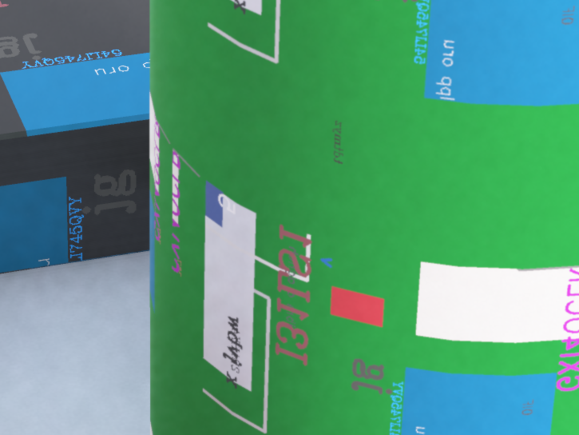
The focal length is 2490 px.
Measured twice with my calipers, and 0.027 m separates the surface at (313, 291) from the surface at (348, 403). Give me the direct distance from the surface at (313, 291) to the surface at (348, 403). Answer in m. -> 0.027 m.
